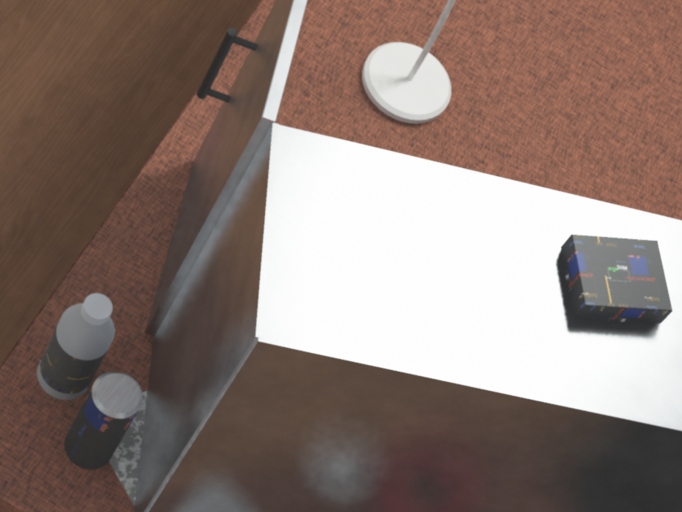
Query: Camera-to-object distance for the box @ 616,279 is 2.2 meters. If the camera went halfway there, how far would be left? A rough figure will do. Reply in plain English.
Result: That comes to 1.1 meters.
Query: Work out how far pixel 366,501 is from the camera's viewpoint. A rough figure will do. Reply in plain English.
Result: 2.3 meters.
